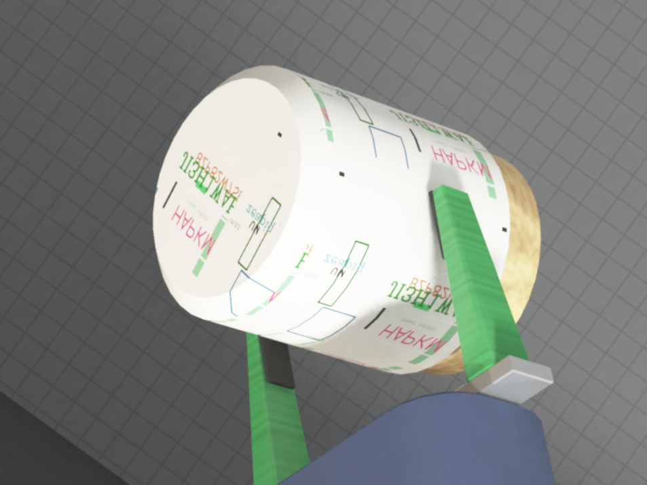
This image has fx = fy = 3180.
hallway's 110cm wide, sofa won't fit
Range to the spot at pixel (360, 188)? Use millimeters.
996
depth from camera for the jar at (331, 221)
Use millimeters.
989
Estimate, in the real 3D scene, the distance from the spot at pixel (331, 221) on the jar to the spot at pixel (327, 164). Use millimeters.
18
